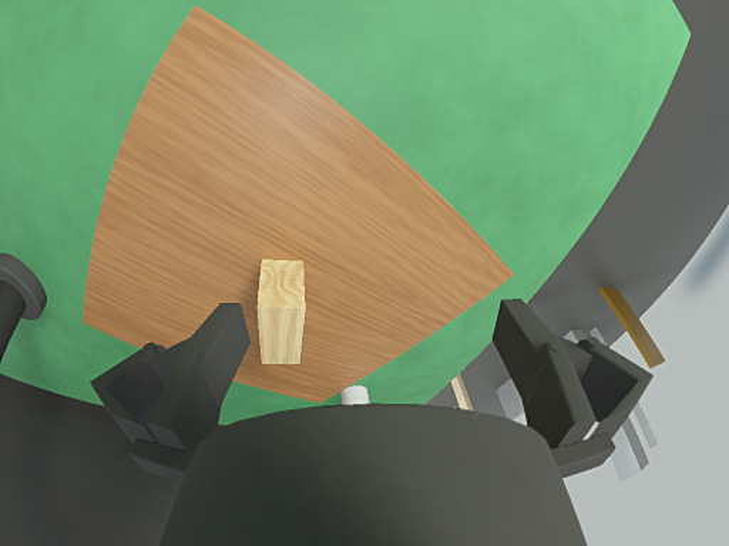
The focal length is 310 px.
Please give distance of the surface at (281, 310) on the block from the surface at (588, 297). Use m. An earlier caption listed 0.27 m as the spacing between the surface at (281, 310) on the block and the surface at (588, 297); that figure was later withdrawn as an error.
Approximately 2.785 m
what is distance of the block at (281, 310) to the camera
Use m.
Approximately 0.213 m
